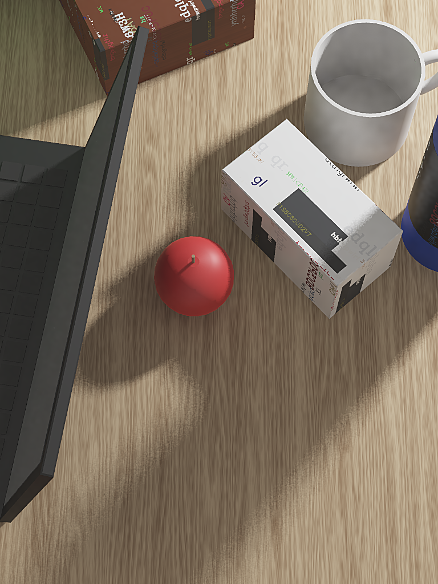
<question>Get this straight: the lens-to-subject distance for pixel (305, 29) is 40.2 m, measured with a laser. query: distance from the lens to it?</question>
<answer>About 40.2 inches, going by the photo. Is 40.2 m a typo?</answer>
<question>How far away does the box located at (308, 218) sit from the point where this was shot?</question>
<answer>about 34.4 inches</answer>
